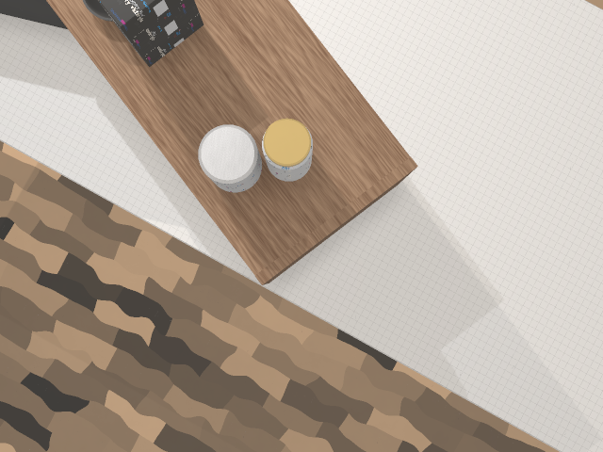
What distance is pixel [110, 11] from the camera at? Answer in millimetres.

about 889 mm

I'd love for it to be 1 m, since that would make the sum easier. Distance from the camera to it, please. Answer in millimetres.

about 889 mm

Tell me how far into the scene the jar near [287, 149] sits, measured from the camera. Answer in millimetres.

about 909 mm

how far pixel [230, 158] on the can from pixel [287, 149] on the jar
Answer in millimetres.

about 78 mm

